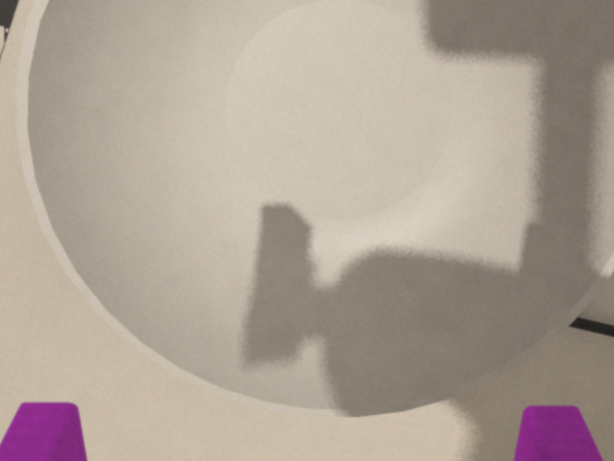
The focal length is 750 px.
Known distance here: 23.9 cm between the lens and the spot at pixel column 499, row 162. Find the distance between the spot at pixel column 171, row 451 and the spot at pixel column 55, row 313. I get 7.5 cm.
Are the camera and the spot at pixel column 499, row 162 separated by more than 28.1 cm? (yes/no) no
